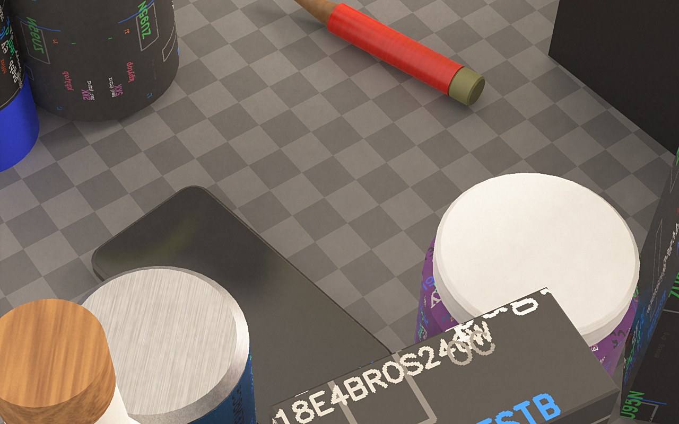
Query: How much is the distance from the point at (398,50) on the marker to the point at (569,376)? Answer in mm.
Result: about 334 millimetres
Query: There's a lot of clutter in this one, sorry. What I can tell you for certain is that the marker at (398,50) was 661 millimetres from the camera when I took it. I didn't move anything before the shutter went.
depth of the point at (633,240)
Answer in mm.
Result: about 445 millimetres
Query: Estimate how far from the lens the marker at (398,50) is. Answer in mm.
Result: 661 millimetres
